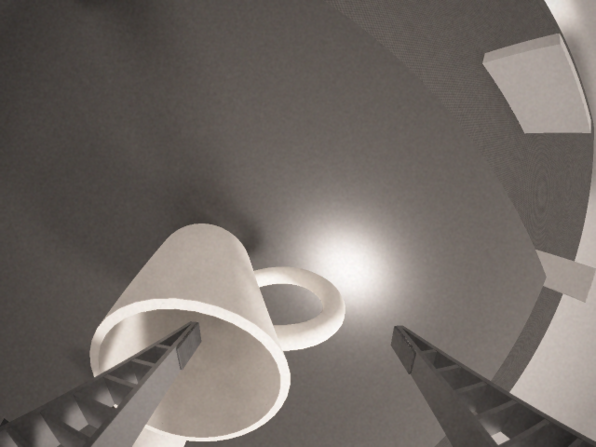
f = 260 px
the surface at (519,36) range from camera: 110.1 centimeters
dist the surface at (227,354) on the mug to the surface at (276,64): 17.9 centimeters
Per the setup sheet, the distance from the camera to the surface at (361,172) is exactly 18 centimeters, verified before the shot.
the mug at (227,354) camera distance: 11.7 centimeters
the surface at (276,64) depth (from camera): 14.9 centimeters
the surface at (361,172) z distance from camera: 18 centimeters
